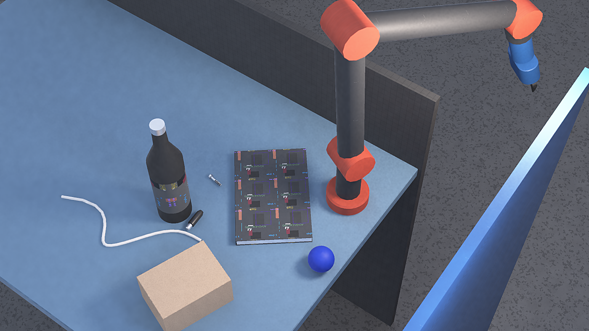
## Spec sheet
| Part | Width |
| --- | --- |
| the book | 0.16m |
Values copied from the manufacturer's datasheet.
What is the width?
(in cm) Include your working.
Real span = 16.0 cm (your figure)
There's nothing to calculate: the width is 16.0 cm.
